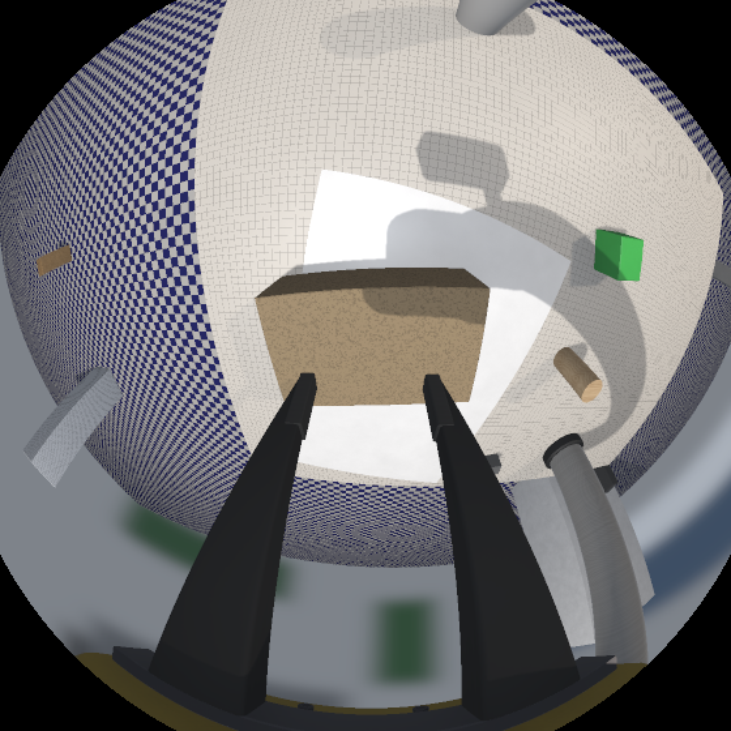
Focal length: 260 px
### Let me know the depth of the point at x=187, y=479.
1929 millimetres

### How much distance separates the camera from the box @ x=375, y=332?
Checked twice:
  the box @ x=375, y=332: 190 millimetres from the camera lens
190 millimetres

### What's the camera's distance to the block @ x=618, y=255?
151 millimetres

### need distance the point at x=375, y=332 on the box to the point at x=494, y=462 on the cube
324 millimetres

